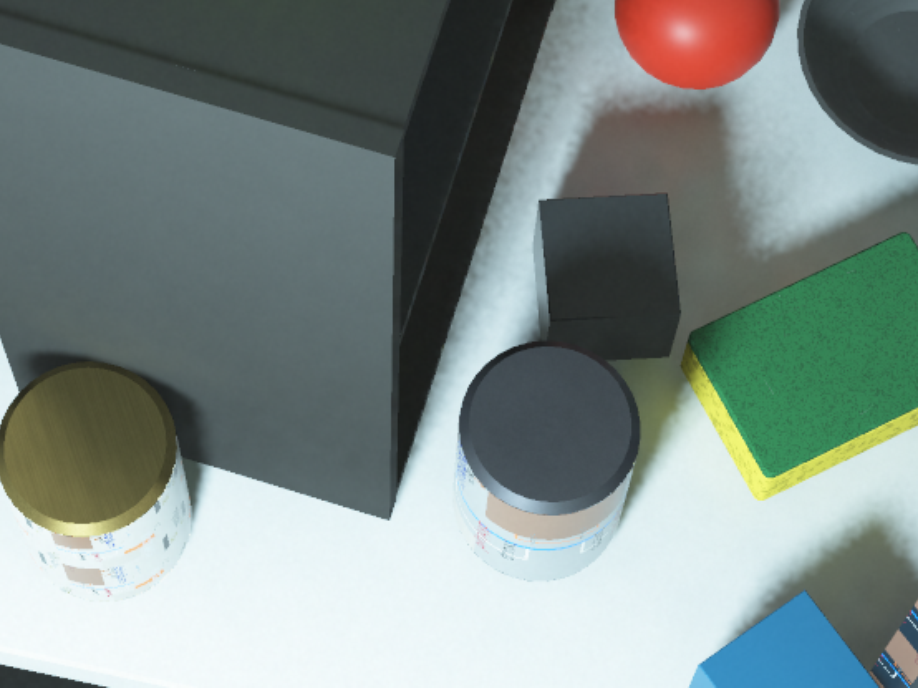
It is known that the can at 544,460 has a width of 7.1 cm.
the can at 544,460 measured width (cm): 7.1
